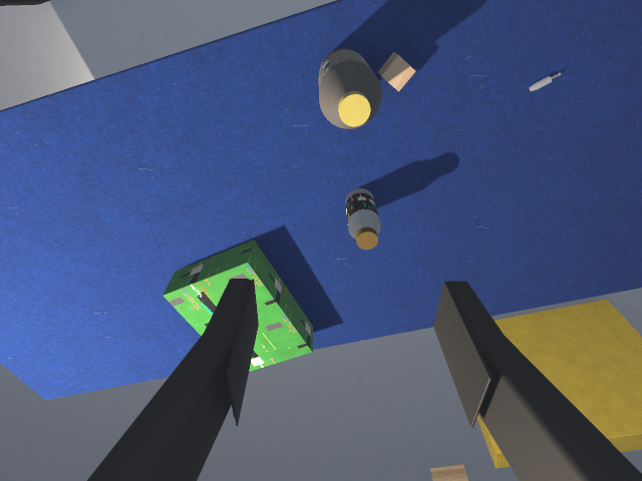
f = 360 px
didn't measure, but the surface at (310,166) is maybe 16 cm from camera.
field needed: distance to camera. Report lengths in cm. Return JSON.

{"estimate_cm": 57}

